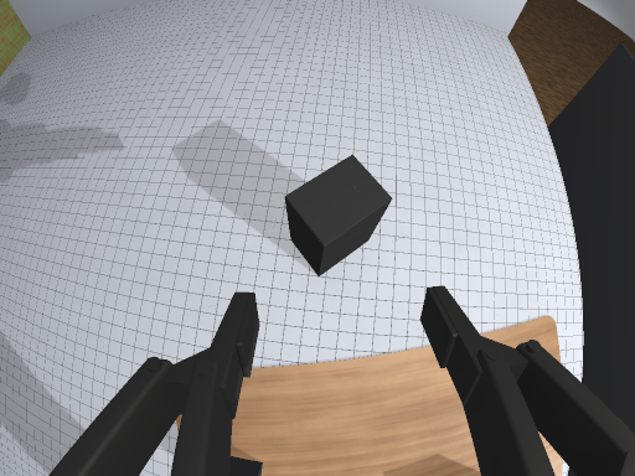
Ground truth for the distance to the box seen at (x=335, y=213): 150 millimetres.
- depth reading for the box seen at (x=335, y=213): 150 millimetres
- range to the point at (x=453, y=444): 170 millimetres
